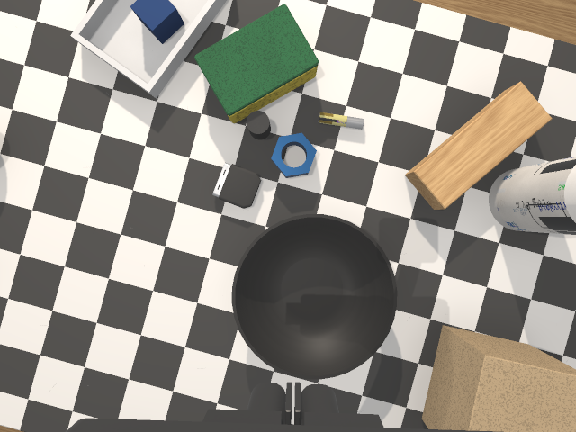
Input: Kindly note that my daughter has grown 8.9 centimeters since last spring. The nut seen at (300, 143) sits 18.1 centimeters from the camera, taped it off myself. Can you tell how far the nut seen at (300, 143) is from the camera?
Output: 18.1 centimeters.
